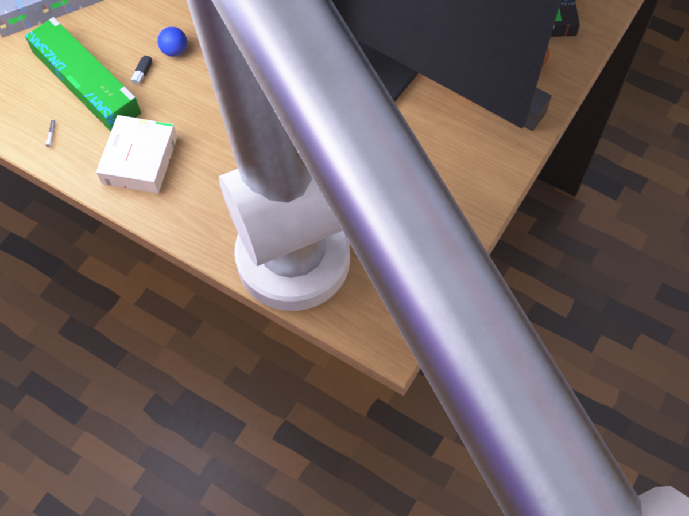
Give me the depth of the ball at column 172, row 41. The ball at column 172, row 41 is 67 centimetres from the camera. 67 centimetres
